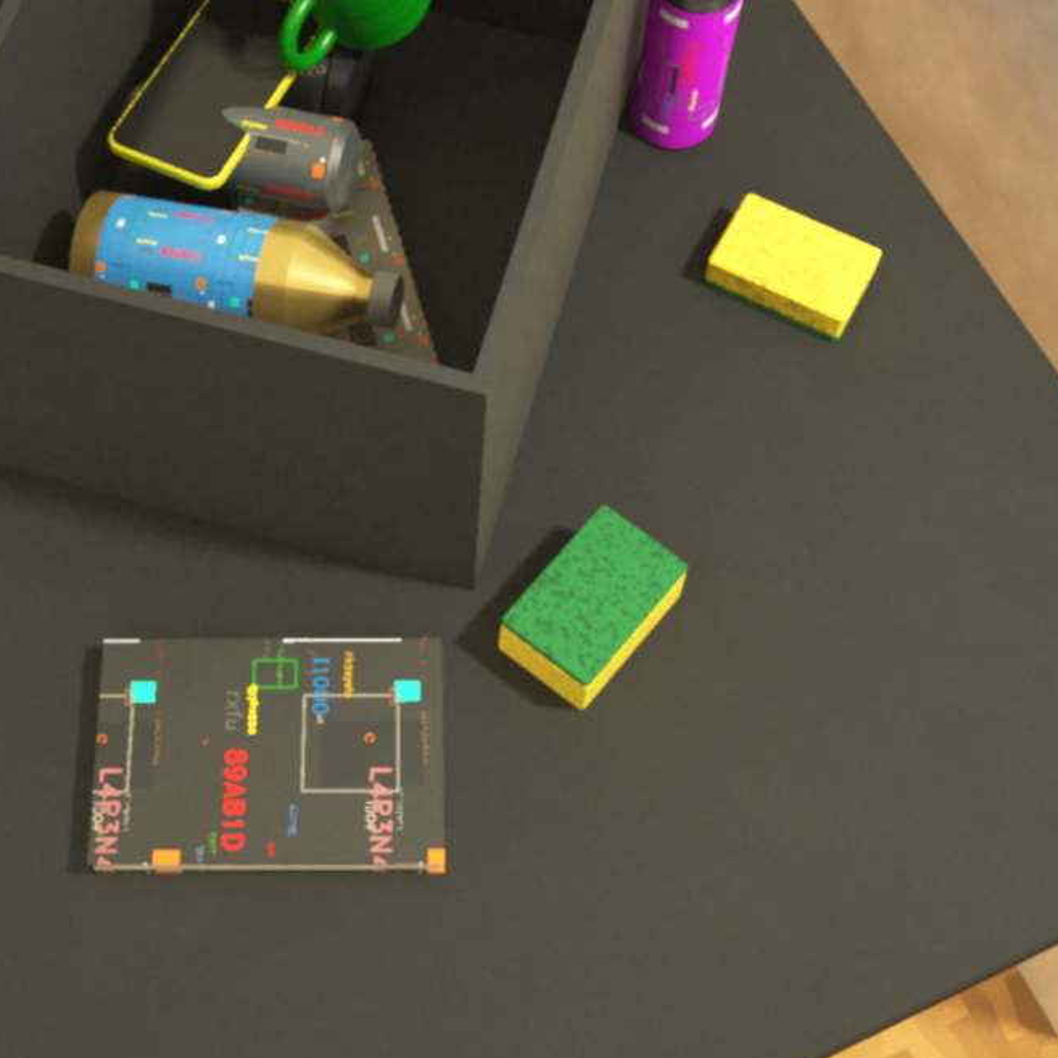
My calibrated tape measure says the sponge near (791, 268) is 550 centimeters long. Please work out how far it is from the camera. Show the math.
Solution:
550 centimeters can't be right, so I'll go by the picture.
True span ≈ 8.8 cm
Edges: (723, 236), (859, 298)
Span in the image = √((859 − 723)² + (298 − 236)²) = 149 px
Focal length ≈ 1930 px
Distance from the camera = focal length × true span / span in the image = 1930 × 8.8 / 149 = 114.0 cm
